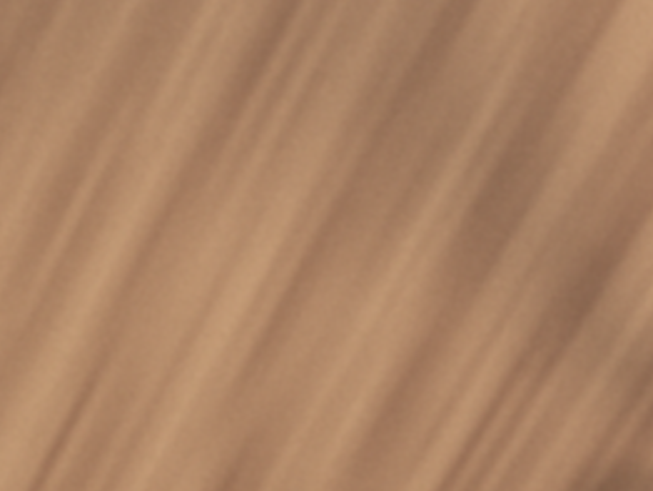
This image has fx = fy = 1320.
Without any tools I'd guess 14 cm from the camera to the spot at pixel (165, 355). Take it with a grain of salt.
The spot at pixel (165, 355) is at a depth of 16.8 cm.
